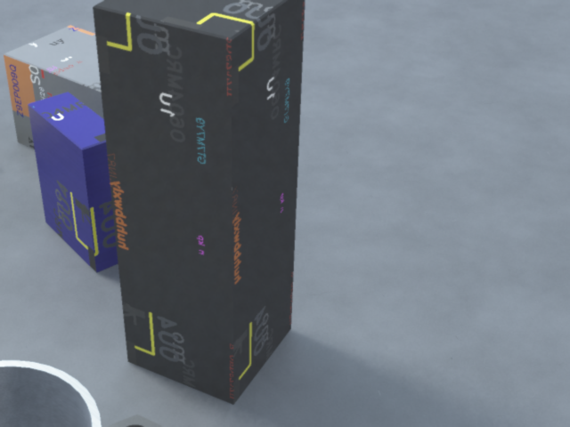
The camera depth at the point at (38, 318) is 51 centimeters.
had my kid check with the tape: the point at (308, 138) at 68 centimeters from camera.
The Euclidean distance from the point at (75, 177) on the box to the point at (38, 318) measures 8 centimeters.
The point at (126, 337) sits 47 centimeters from the camera.
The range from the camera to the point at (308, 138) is 68 centimeters.
